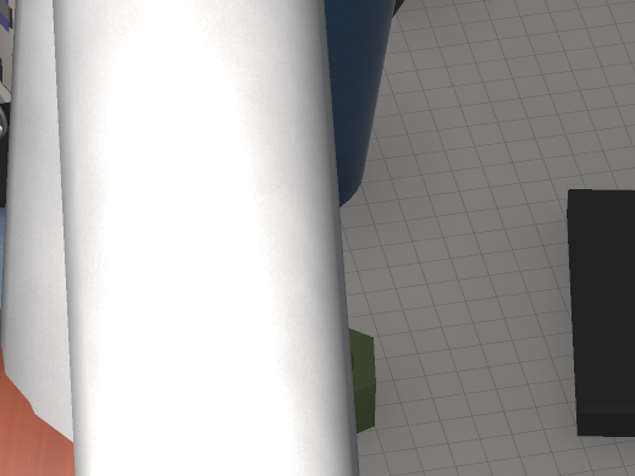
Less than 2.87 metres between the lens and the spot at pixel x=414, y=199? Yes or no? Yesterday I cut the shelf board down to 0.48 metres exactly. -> yes
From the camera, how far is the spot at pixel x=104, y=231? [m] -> about 1.37 metres
